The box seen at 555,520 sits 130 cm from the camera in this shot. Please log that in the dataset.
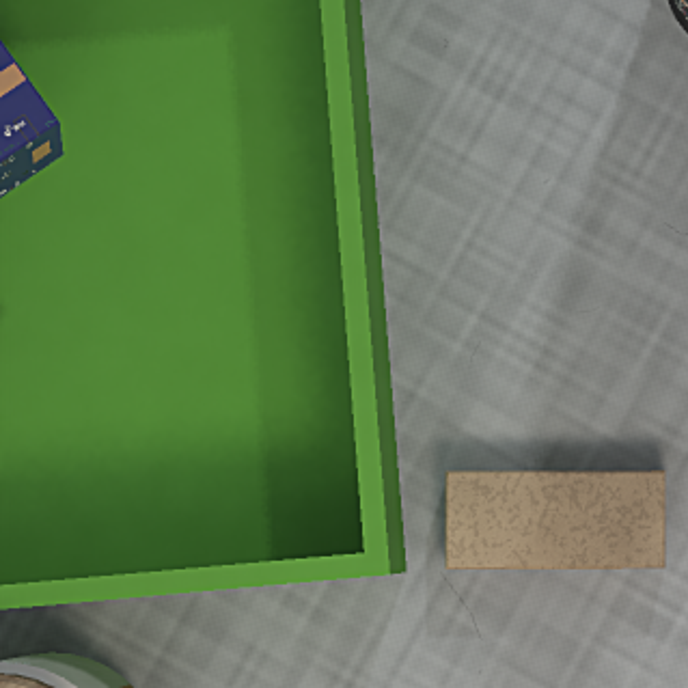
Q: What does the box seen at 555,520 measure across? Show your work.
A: Distance from the camera = 130.0 cm (as stated)
Edge pixels: (556, 471), (556, 568)
Apparent span = 568 - 471 = 97 px
Focal length: about 3820 px
Real span = distance from the camera * apparent span / focal length = 130.0 * 97 / 3820 = 3.3 cm
